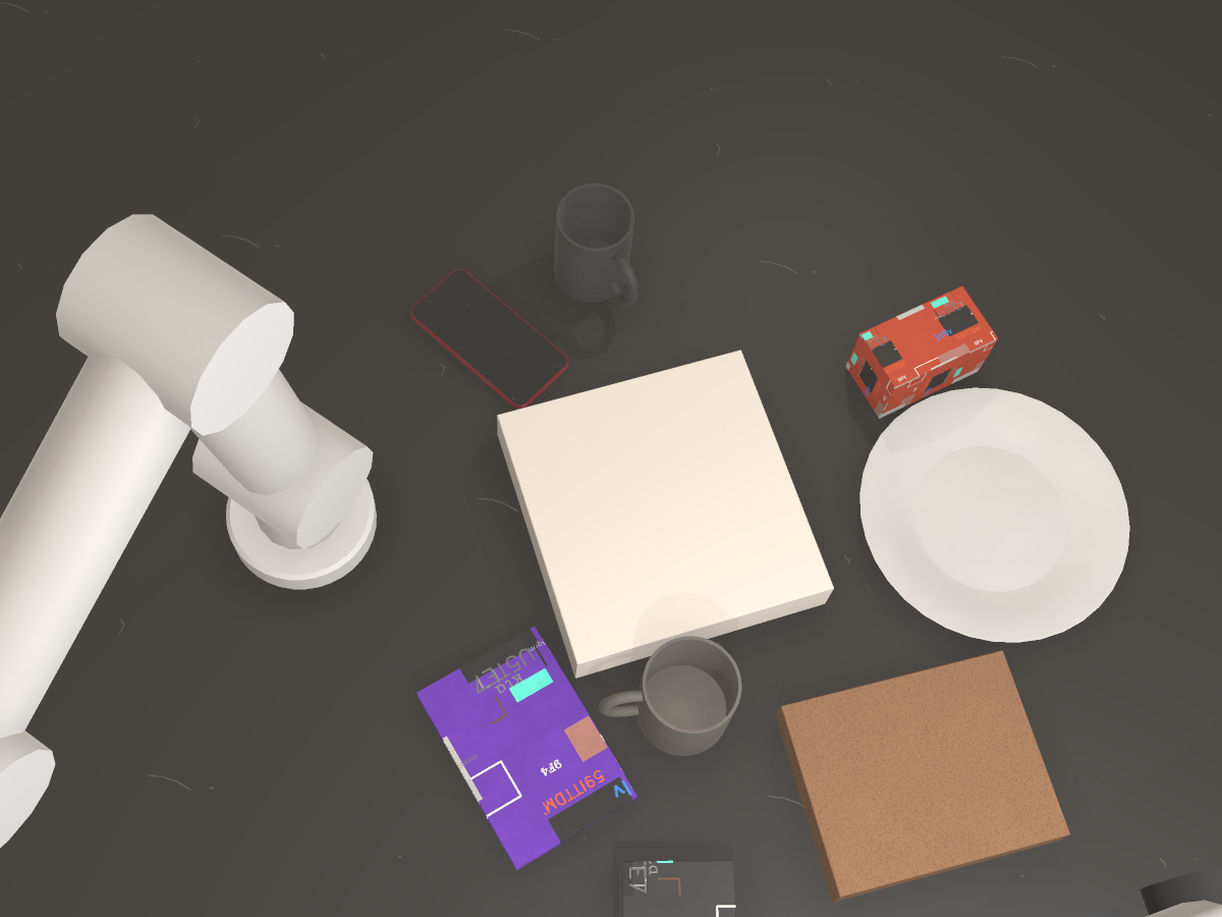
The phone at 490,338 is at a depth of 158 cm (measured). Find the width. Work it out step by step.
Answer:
Depth = 158.0 cm (given)
Edge pixels: (465, 366), (512, 311)
Span in pixels = sqrt((512 - 465)^2 + (366 - 311)^2) = 72 px
Focal length: about 1580 px
Actual span = depth * span in pixels / focal length = 158.0 * 72 / 1580 = 7.2 cm
